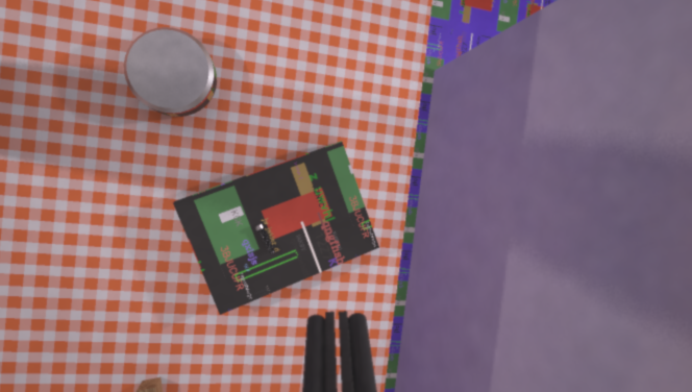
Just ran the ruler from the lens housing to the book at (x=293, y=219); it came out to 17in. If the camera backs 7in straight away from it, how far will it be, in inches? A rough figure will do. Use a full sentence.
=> That would be 24in.
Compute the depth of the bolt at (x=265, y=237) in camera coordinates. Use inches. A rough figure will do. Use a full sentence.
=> The range from the camera to the bolt at (x=265, y=237) is 16in.
